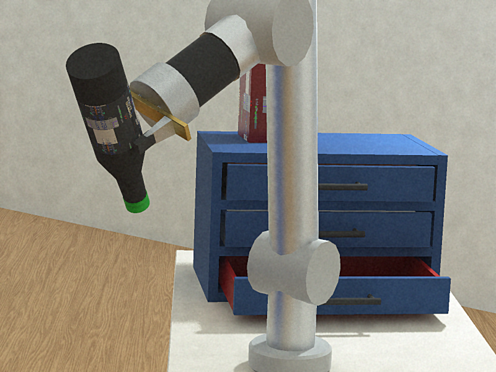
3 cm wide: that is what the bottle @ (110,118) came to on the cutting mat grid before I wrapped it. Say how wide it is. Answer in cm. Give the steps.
True size ≈ 3.0 cm (your figure)
There's nothing to calculate: the width is 3.0 cm.
